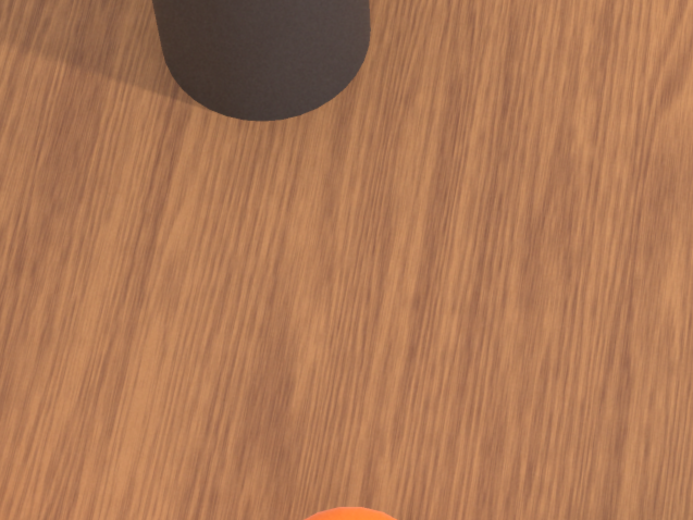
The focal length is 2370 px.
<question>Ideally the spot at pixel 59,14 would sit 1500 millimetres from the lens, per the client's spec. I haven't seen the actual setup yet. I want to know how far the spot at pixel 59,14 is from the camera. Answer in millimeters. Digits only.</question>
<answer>991</answer>
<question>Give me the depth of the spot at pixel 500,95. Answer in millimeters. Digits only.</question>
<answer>965</answer>
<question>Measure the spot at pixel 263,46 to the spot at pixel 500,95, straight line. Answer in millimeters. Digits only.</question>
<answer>109</answer>
